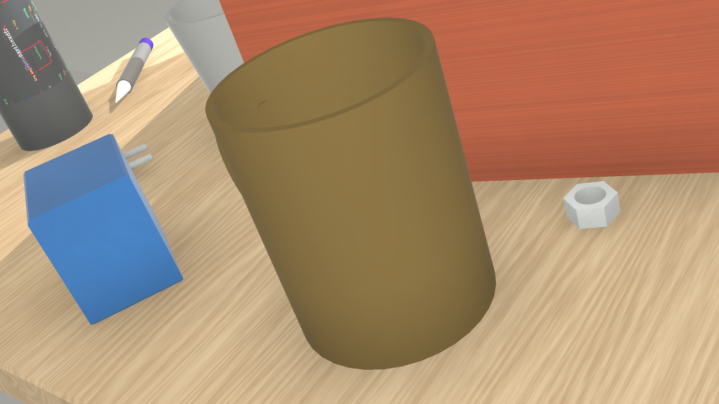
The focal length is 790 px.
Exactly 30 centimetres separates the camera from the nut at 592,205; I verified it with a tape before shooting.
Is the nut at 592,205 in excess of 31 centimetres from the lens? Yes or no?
No
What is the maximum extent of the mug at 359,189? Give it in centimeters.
12
